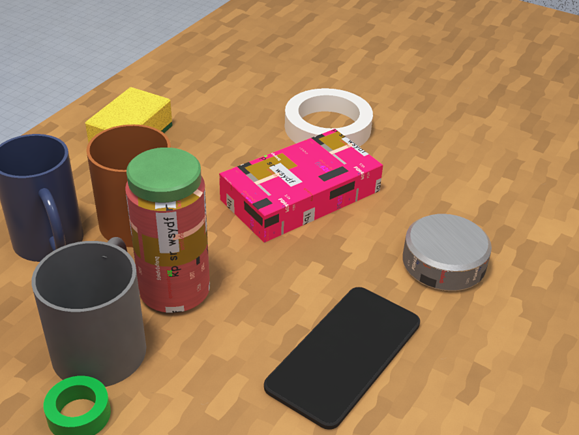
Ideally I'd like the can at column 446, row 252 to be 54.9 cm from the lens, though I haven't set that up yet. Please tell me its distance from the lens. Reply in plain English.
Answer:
The depth of the can at column 446, row 252 is 77.3 cm.
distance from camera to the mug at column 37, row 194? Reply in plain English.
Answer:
The mug at column 37, row 194 sits 74.5 cm from the camera.
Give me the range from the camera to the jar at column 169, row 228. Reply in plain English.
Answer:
The depth of the jar at column 169, row 228 is 67.6 cm.
